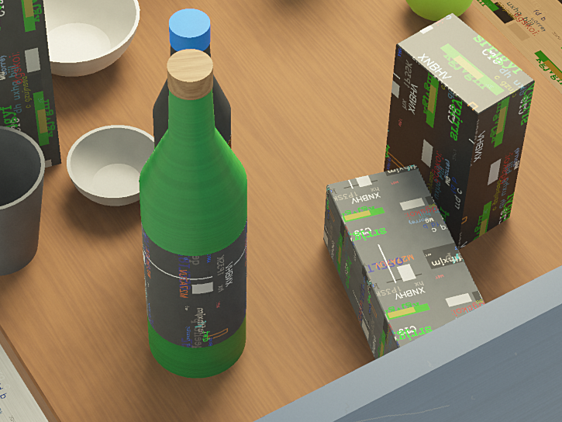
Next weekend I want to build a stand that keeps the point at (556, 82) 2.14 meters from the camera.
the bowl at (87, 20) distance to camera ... 1.58 meters
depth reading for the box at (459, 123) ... 1.32 meters
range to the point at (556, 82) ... 2.85 meters
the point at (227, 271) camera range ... 1.25 meters
